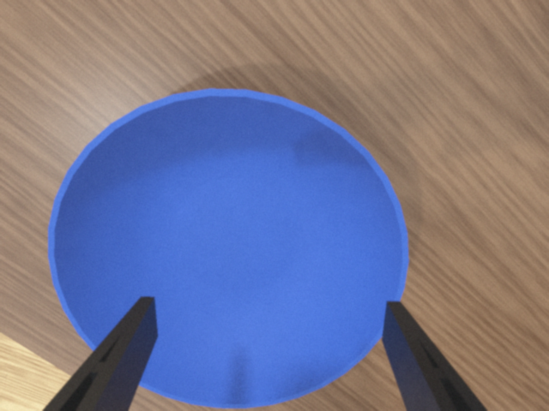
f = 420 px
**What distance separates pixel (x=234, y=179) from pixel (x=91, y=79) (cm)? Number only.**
9.1

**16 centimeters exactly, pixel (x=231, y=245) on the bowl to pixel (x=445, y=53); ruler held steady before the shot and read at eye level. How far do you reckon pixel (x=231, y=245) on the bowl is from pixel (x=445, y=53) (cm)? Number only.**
16

